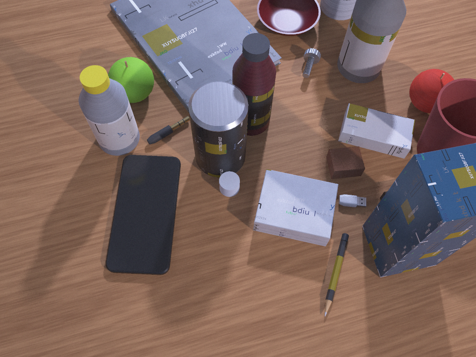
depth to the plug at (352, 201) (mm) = 592
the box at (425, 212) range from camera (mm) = 419
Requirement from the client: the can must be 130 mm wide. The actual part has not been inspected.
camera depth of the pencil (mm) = 554
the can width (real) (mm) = 62
